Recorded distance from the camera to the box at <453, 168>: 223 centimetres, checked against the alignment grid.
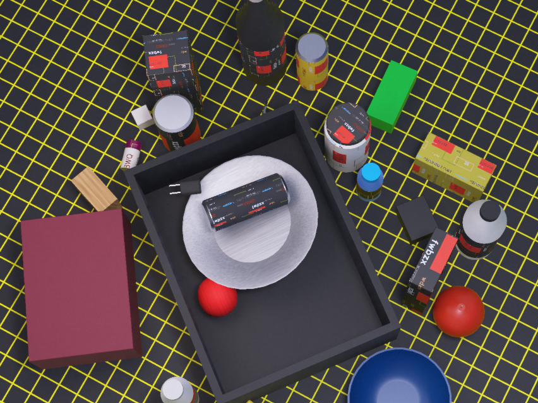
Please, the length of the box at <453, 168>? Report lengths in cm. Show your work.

Distance from the camera = 223.0 cm (your figure)
Opposite edges: (418, 151), (486, 184)
Apparent span = √((486 − 418)² + (184 − 151)²) = 76 px
Focal length ≈ 1180 px
True span = distance from the camera × apparent span / focal length = 223.0 × 76 / 1180 = 14.4 cm
